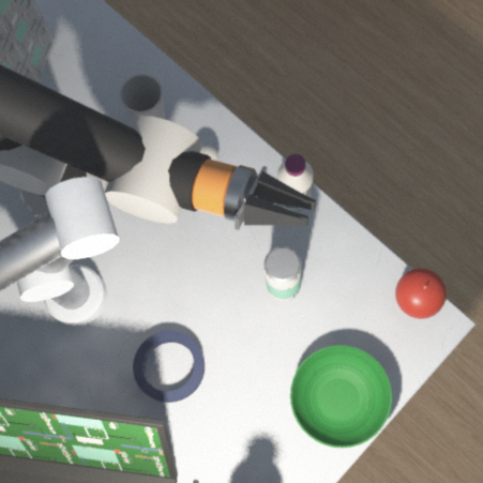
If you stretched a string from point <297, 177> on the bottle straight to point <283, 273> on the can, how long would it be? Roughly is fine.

15 centimetres

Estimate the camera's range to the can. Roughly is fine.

113 centimetres

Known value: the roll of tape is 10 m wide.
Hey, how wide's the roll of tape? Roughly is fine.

10 m can't be right. It looks like about 10 centimetres.

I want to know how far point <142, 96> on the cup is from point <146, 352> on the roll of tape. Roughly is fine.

41 centimetres

